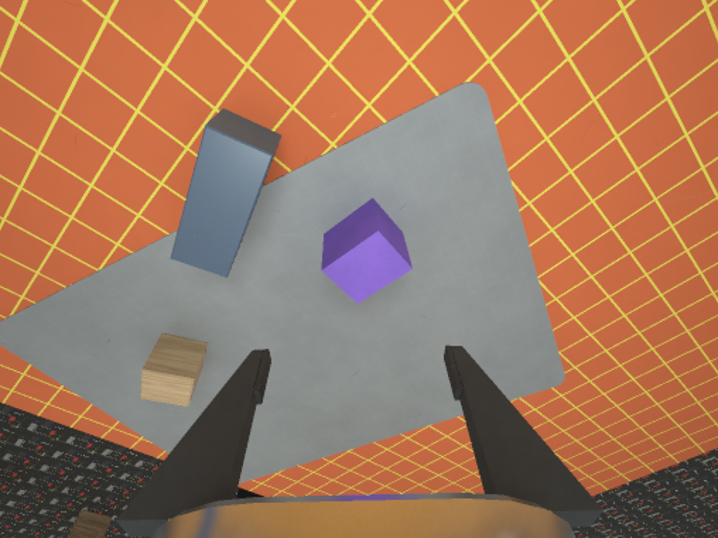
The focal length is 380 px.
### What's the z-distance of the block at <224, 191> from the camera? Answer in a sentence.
The block at <224, 191> has a depth from the camera of 214mm.

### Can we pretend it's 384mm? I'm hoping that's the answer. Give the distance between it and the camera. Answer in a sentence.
The block at <224, 191> sits 214mm from the camera.

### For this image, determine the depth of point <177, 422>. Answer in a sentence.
The depth of point <177, 422> is 408mm.

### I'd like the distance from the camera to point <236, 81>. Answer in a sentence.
Along the camera's viewing axis, point <236, 81> is 216mm out.

